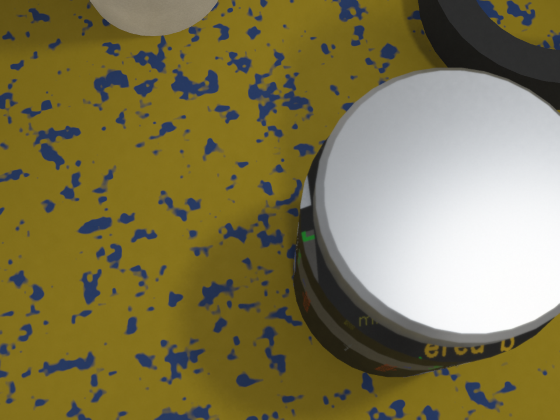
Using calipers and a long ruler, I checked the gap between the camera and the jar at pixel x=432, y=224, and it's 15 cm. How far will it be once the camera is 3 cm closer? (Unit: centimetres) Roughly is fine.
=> 12 cm
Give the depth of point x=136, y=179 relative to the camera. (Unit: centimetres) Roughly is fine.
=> about 26 cm
